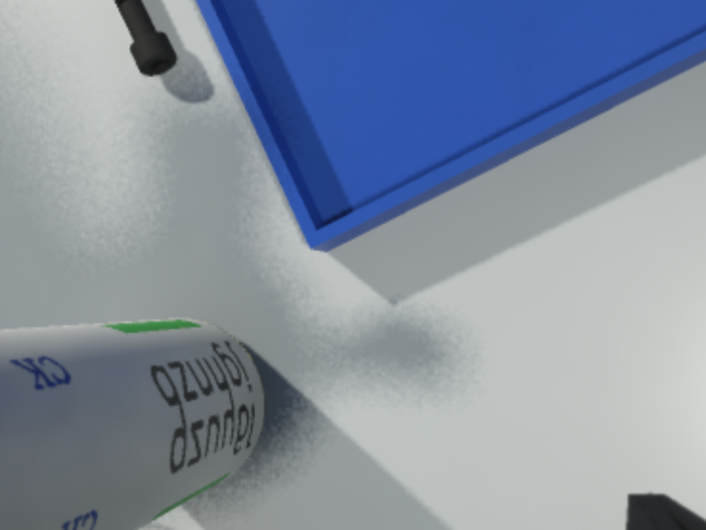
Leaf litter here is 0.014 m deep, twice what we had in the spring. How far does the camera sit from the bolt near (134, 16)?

About 0.251 m.

